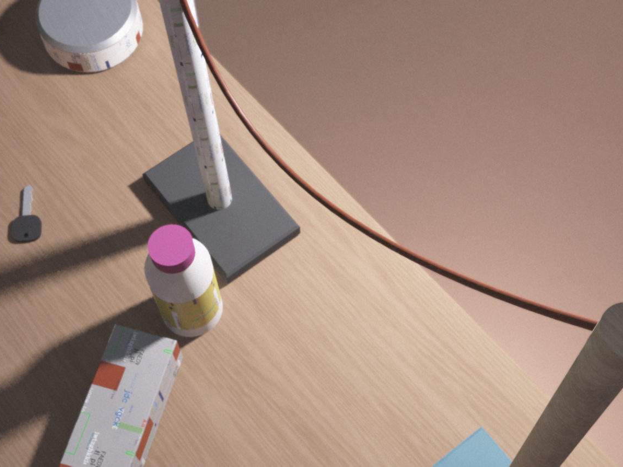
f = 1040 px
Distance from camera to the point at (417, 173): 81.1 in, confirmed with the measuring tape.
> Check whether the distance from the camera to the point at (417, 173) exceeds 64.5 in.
yes
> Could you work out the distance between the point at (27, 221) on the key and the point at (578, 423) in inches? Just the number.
27
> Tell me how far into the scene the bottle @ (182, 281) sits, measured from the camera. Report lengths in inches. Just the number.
36.5
